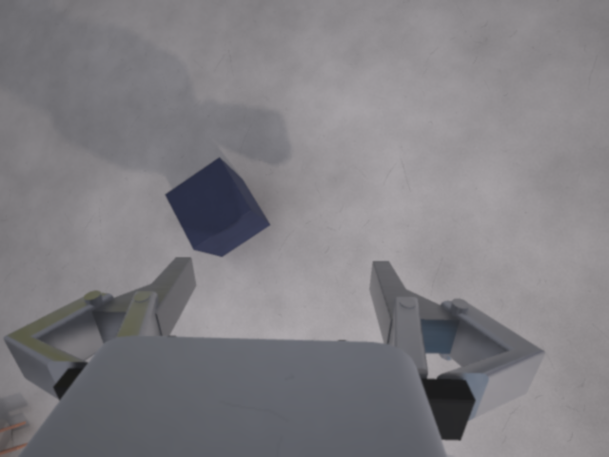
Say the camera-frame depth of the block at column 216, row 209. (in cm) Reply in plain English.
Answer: I'd estimate 17.4 cm.
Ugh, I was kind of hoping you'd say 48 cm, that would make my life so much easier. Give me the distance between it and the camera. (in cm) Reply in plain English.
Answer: Looks like 17.4 cm.
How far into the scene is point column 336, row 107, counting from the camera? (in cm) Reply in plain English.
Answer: Somewhere near 21.6 cm.
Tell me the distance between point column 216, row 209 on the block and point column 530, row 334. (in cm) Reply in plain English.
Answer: Somewhere around 17.9 cm.
